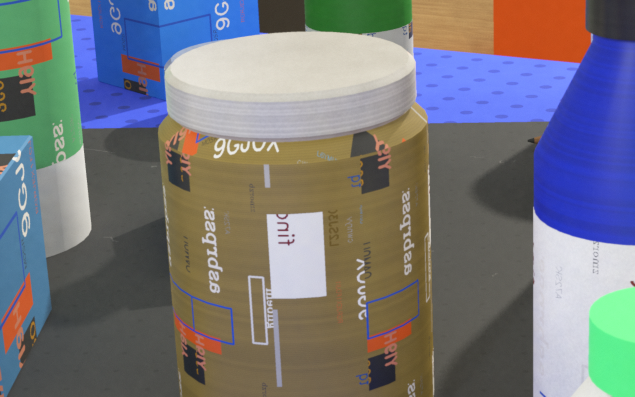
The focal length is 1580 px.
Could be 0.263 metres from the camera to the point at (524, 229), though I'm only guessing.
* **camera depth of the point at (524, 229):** 0.686 metres
